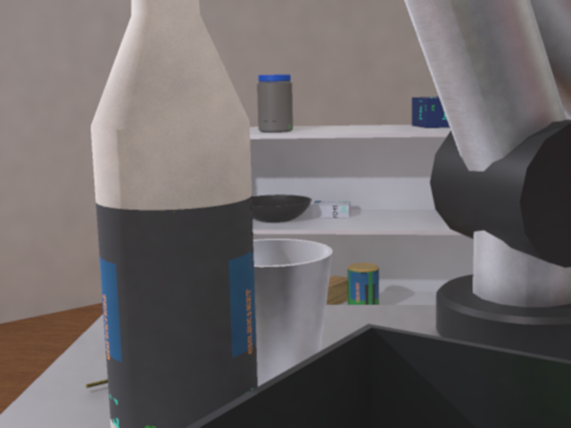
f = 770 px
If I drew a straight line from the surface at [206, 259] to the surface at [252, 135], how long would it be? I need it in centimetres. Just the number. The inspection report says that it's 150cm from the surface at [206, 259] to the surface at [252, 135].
150
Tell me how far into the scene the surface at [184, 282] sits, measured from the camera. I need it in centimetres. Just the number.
38.5
